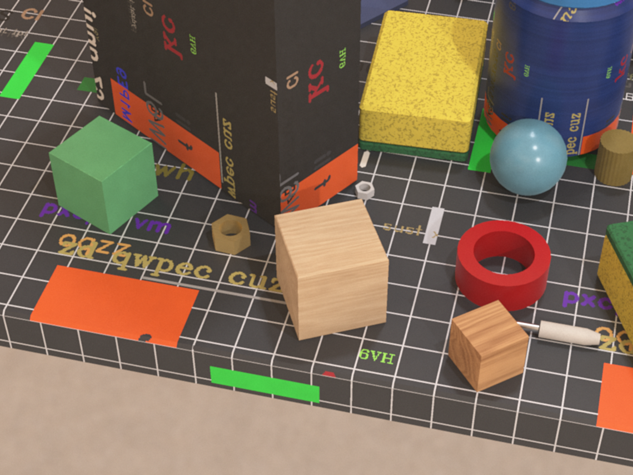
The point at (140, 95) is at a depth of 77cm.
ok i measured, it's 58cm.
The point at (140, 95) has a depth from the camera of 58cm.
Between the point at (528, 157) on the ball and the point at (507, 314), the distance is 8cm.
